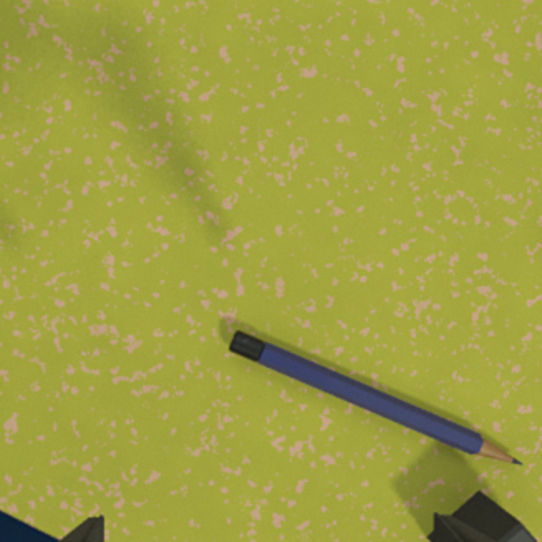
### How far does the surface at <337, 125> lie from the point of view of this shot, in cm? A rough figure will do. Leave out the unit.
22

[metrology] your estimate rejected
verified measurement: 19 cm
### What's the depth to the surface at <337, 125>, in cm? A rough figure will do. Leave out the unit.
19

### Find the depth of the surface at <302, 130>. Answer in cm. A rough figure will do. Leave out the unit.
19

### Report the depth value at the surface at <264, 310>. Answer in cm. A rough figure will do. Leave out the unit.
18

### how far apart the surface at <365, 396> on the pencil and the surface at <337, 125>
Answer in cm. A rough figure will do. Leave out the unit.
11

